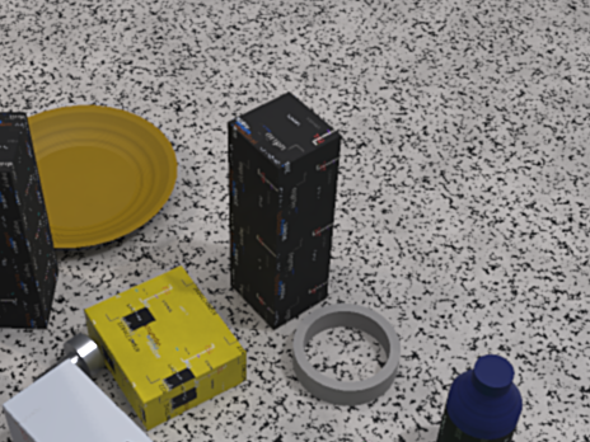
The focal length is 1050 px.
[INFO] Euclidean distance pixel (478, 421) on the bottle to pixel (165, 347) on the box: 268 millimetres
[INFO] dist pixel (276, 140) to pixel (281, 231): 81 millimetres
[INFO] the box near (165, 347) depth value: 886 millimetres
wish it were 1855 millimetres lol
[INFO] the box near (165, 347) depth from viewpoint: 886 millimetres
